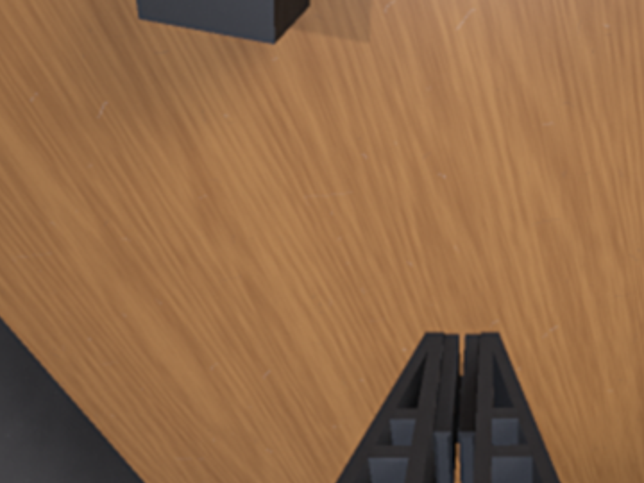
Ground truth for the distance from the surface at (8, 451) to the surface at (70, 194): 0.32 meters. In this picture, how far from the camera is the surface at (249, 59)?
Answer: 0.233 meters
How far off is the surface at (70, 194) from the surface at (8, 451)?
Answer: 0.32 meters
